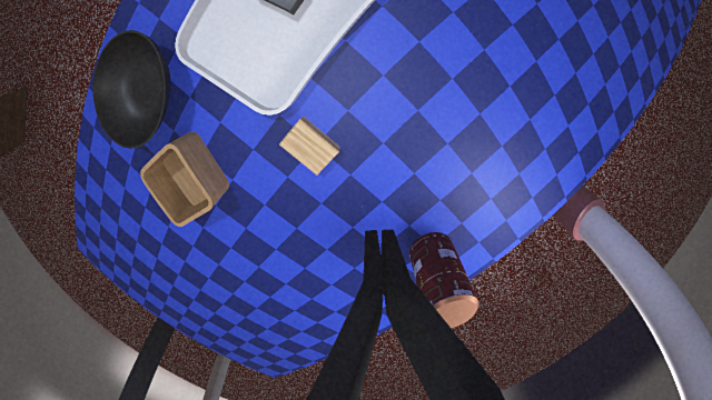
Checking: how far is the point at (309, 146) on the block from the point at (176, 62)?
Around 205 mm.
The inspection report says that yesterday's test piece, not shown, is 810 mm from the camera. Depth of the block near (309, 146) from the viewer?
Around 265 mm.
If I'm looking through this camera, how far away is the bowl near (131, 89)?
Around 230 mm.
